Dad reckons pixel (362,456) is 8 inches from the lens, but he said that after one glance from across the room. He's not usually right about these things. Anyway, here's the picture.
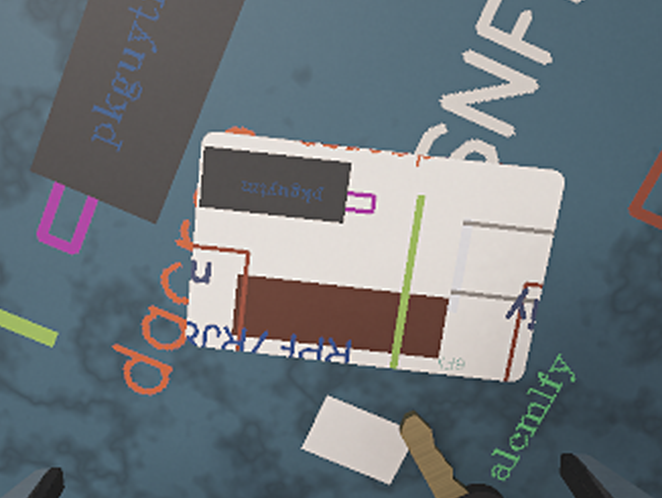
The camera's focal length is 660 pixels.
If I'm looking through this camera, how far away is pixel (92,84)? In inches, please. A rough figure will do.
About 6 inches
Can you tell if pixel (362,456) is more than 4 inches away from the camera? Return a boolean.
True
